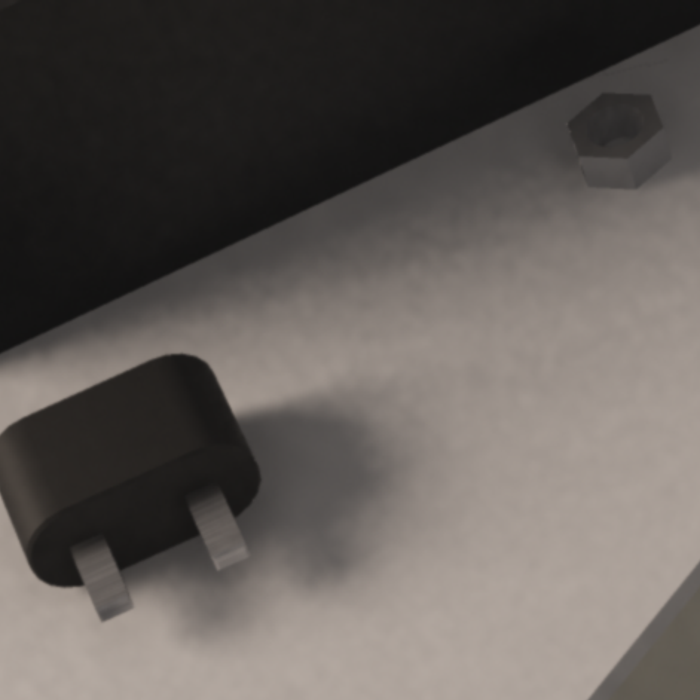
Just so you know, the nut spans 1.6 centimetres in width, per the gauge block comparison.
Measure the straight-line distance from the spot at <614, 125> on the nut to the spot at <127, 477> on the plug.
Approximately 11.9 centimetres.
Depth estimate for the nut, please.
Approximately 73.1 centimetres.
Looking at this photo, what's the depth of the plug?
Approximately 69 centimetres.
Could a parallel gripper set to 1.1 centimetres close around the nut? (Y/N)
N.
